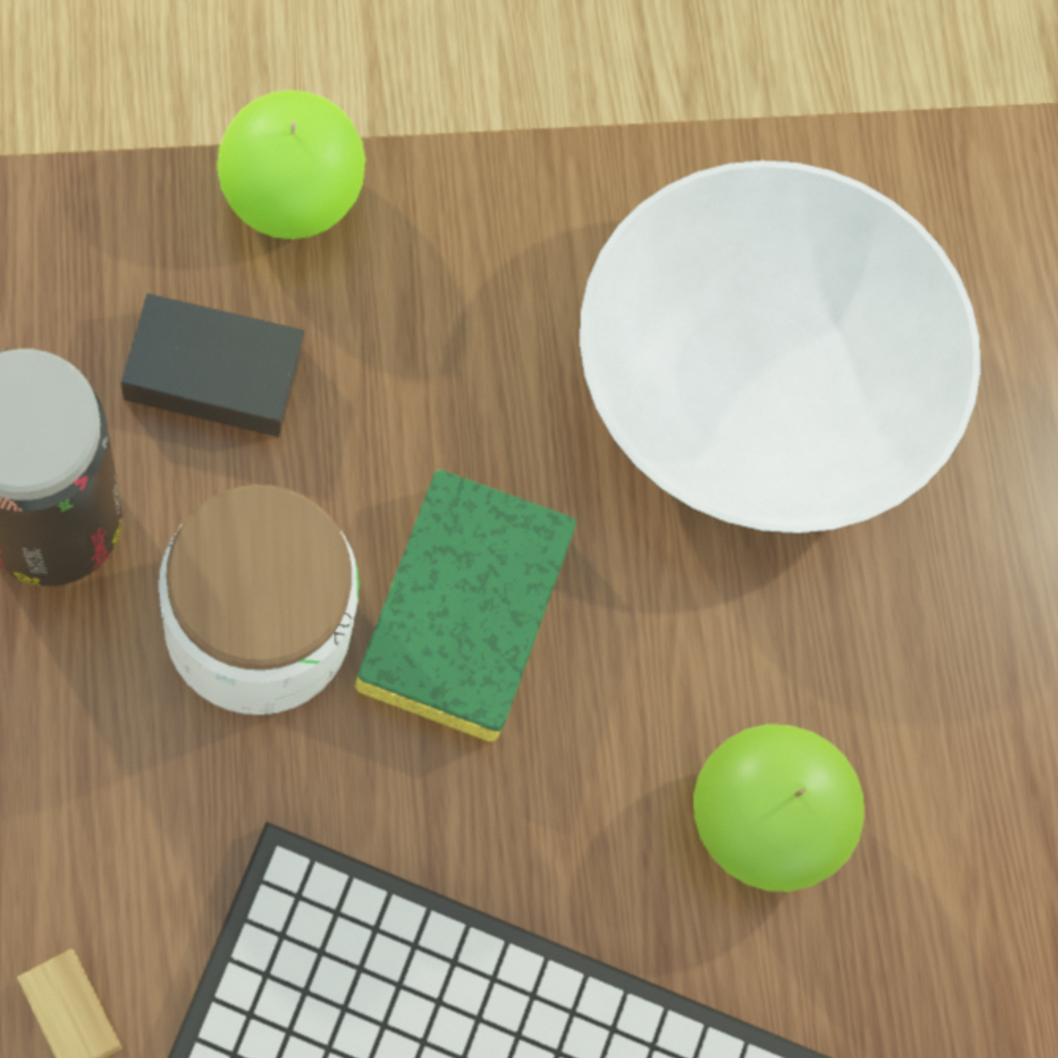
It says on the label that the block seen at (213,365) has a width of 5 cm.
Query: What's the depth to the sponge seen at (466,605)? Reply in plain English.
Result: In camera coordinates, the sponge seen at (466,605) has a depth of 94 cm.
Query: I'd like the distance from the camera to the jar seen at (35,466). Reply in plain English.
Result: The jar seen at (35,466) sits 84 cm from the camera.
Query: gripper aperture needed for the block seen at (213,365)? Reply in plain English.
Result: The physical width of the block seen at (213,365) comes out to 5 cm.
